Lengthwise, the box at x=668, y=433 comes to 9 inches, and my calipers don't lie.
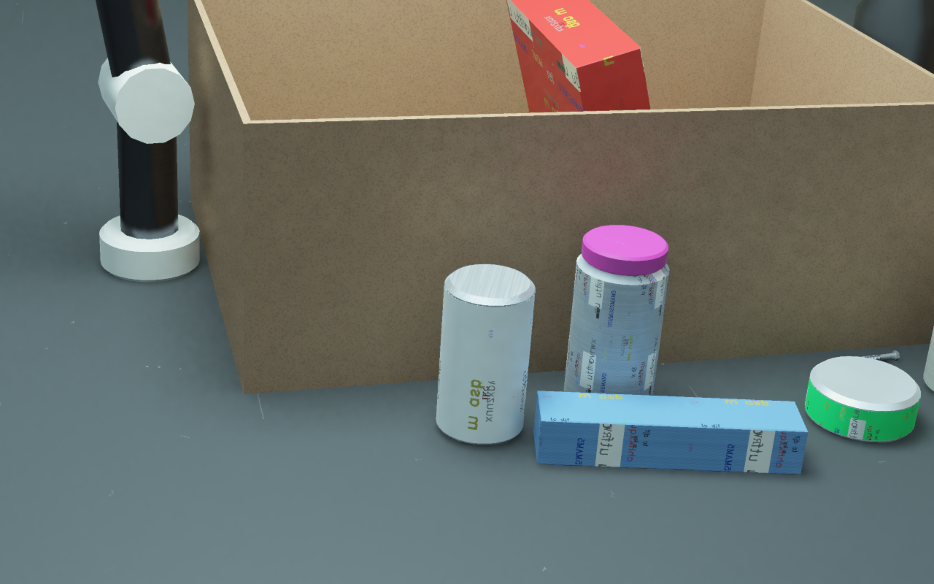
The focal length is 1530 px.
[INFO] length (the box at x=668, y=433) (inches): 9
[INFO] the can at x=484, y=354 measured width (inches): 3
